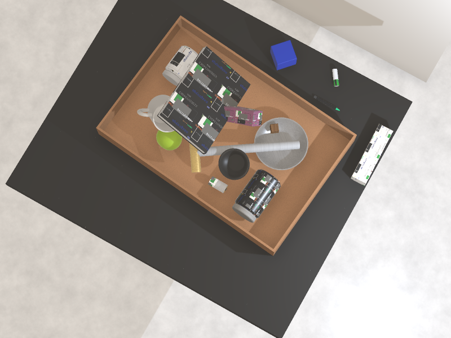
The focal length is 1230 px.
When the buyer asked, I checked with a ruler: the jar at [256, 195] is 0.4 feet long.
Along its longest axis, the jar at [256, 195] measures 0.4 feet.
